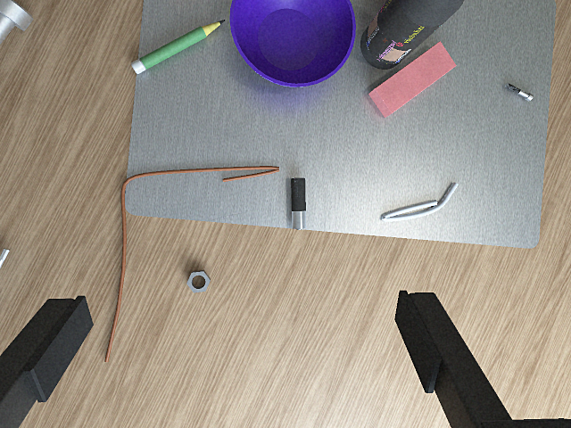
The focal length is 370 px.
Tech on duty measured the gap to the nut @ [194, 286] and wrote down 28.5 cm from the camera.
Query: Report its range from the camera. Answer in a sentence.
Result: The depth at the nut @ [194, 286] is 28.5 cm.
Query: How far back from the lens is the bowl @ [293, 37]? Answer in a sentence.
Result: The range from the camera to the bowl @ [293, 37] is 29.9 cm.
